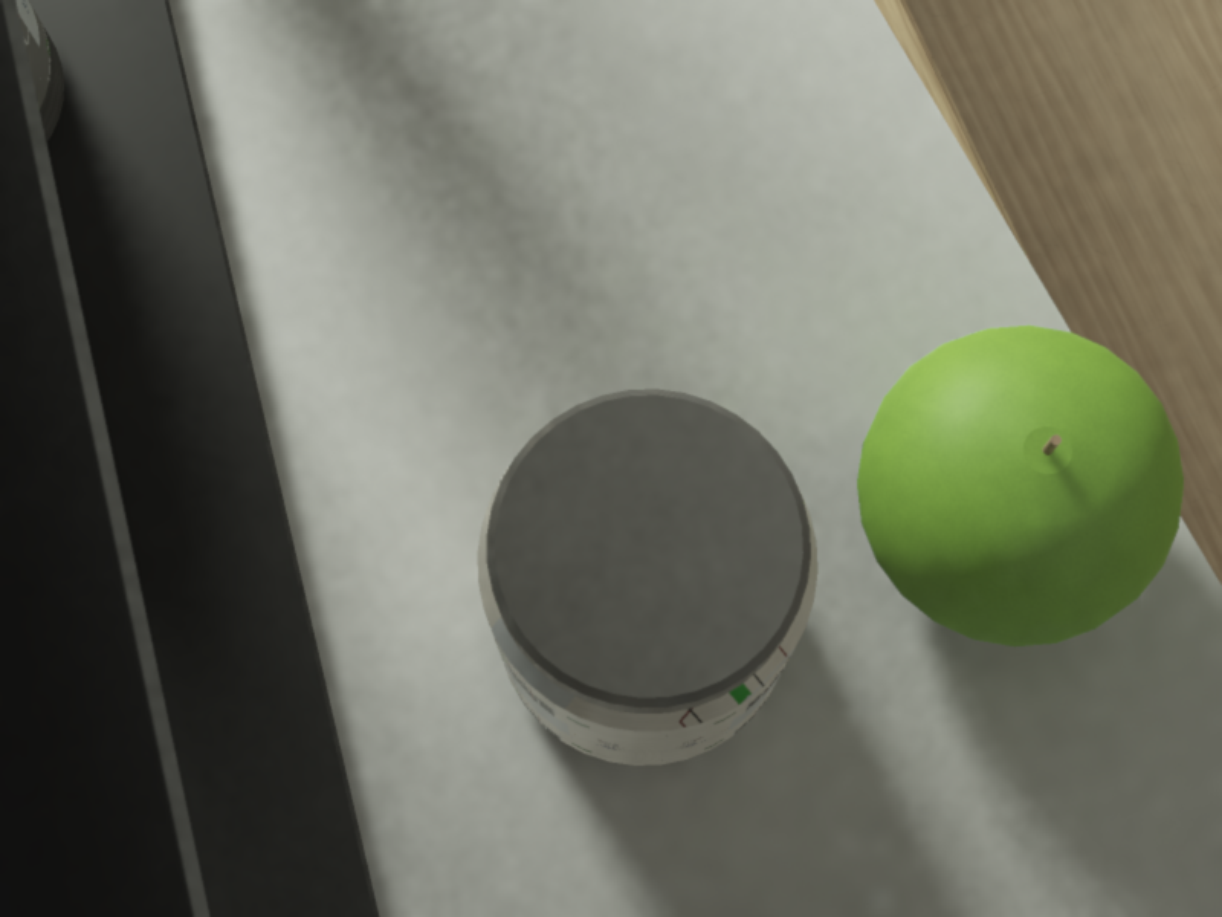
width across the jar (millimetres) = 77
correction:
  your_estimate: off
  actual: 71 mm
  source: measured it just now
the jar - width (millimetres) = 71
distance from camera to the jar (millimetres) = 430
